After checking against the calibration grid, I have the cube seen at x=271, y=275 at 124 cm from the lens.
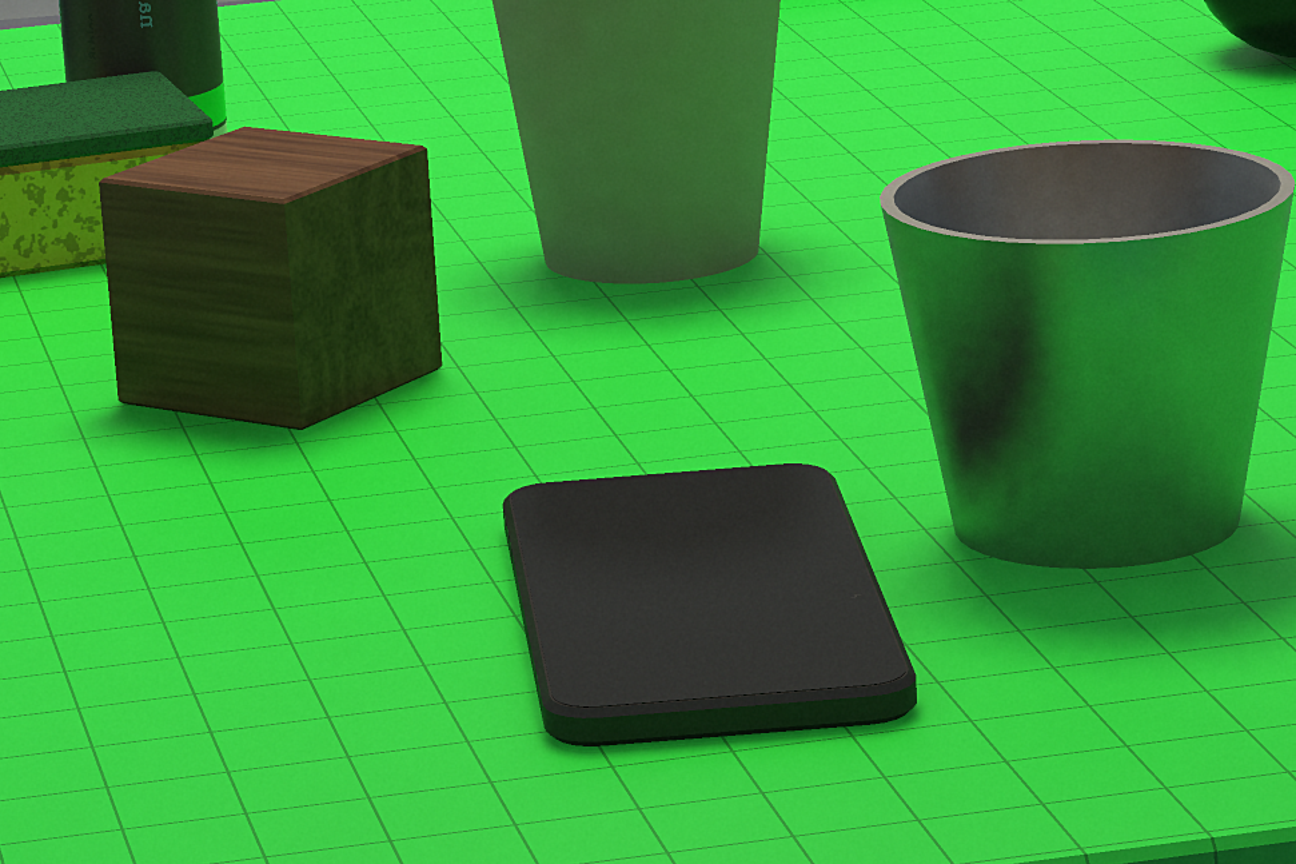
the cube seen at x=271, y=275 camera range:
124 cm
